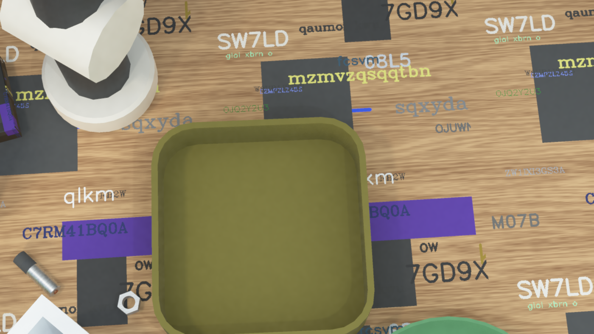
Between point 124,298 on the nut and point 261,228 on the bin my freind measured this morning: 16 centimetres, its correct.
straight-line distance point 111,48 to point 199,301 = 28.1 centimetres
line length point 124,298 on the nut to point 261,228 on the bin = 16 centimetres
